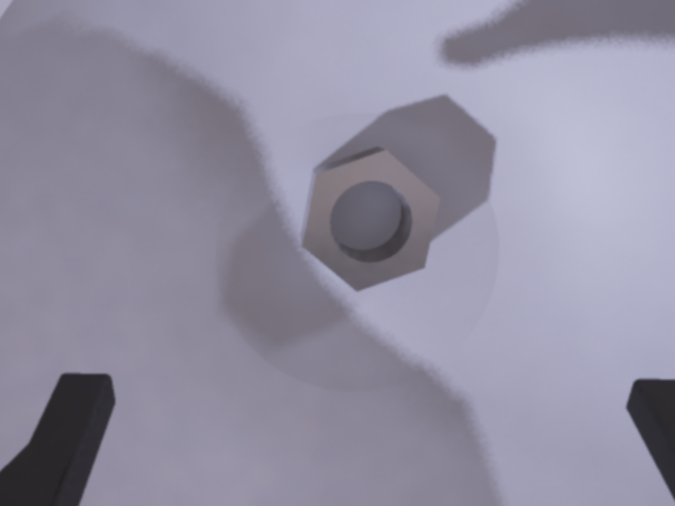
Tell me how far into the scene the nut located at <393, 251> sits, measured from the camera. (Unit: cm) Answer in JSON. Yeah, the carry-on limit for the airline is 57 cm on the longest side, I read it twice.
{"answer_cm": 18.9}
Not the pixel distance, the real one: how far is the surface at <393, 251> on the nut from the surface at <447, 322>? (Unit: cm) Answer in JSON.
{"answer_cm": 3.3}
